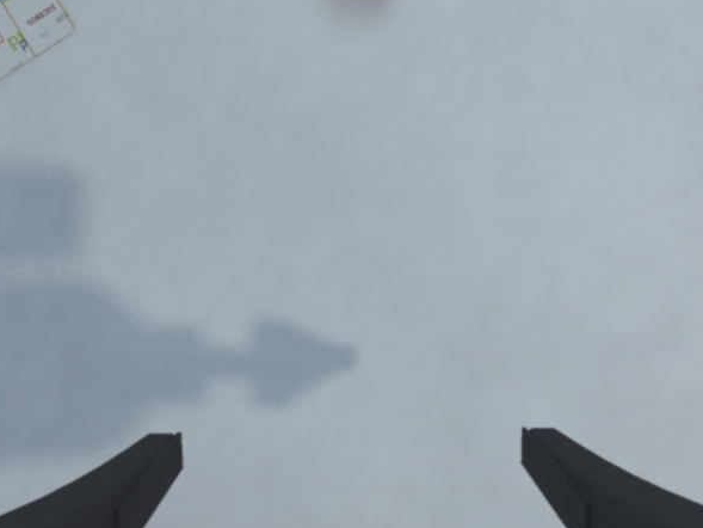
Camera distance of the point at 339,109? 149mm
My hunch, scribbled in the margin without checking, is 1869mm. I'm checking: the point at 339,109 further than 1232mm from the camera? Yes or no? no
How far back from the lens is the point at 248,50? 147mm
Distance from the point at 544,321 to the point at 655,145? 73mm
